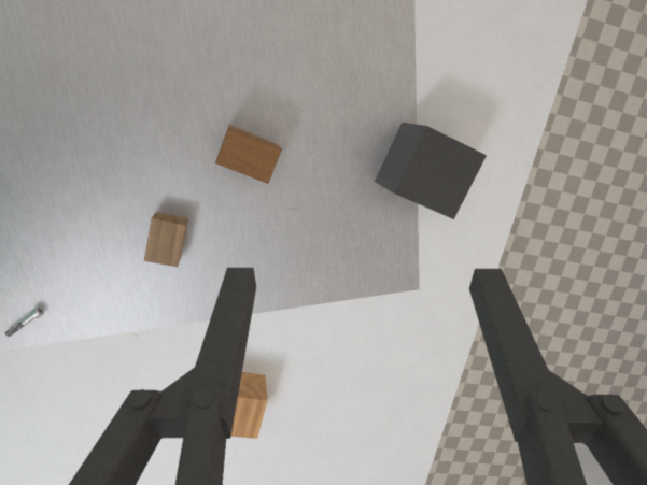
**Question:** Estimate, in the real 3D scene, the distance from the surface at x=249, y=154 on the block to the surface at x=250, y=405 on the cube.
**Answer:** 227 millimetres

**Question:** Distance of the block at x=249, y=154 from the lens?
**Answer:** 352 millimetres

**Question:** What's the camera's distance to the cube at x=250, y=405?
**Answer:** 421 millimetres

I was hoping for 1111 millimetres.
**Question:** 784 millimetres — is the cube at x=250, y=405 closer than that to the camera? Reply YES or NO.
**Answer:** YES

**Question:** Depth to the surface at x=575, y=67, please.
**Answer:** 1330 millimetres

